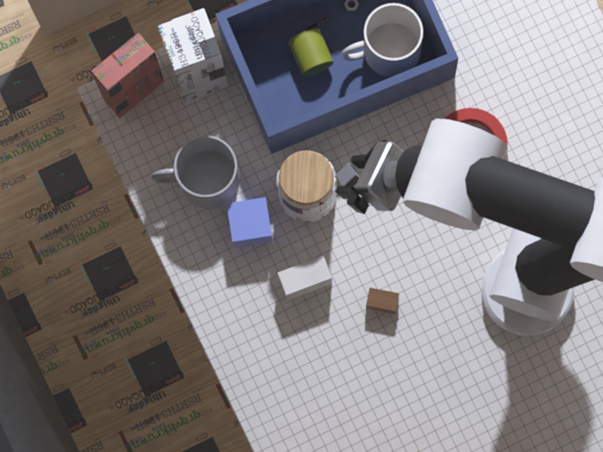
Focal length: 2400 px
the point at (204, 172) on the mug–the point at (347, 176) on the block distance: 45 cm.
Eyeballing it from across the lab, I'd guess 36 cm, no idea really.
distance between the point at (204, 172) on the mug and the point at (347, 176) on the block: 45 cm.
